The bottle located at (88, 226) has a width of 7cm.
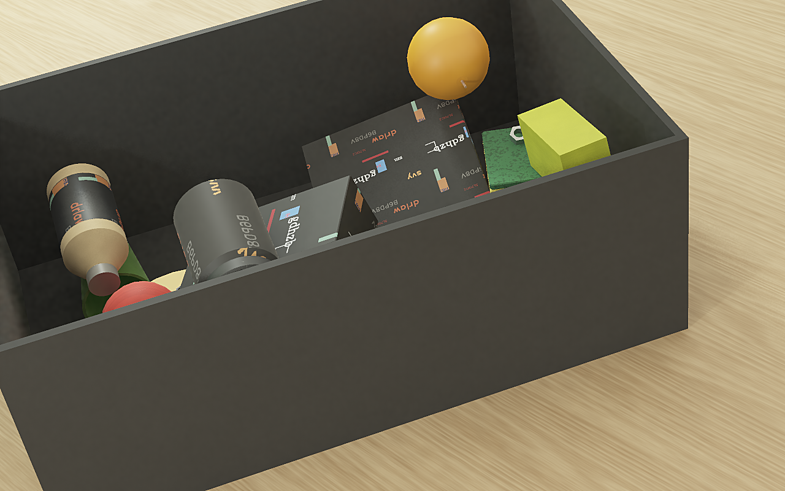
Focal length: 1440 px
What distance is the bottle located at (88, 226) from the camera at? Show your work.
Physical span = 7.0 cm (your figure)
Edges: (58, 238), (120, 221)
Span in the image = sqrt((120 - 58)**2 + (238 - 221)**2) = 64 px
Distance = focal length * physical span / span in the image = 1440 * 7.0 / 64 = 157.5 cm
